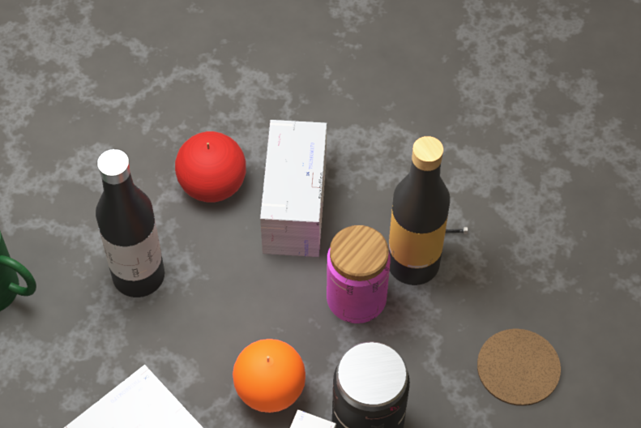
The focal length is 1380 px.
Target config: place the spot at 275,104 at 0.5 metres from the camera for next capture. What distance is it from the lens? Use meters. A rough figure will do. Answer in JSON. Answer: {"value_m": 1.7}
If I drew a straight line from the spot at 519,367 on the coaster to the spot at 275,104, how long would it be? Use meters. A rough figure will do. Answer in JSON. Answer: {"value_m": 0.4}
